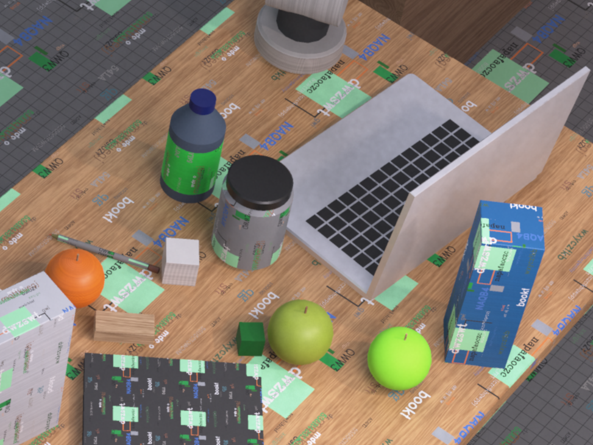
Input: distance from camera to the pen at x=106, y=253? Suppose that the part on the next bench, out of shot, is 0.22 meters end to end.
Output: 3.2 meters
